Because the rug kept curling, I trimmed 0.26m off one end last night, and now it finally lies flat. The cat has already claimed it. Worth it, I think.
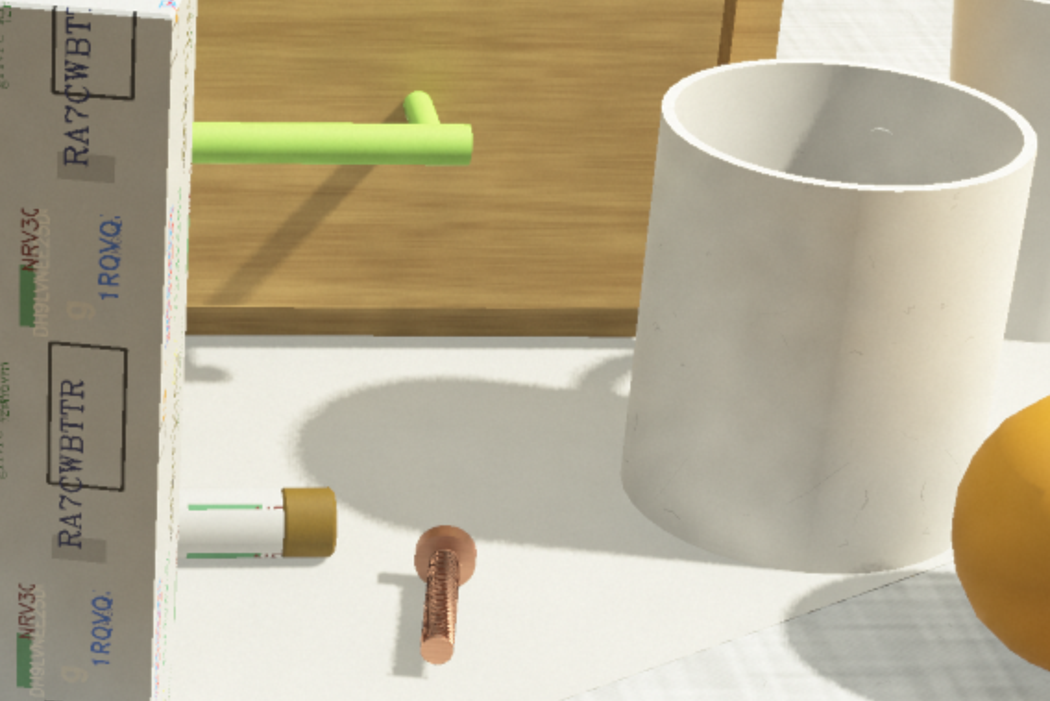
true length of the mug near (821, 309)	0.137m
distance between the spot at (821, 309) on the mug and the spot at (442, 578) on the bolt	0.111m
